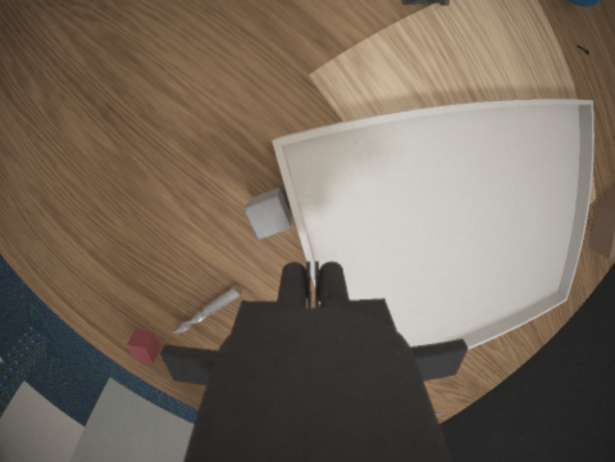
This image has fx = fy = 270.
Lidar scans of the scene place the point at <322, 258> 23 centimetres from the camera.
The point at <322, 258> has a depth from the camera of 23 centimetres.
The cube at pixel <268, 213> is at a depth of 19 centimetres.
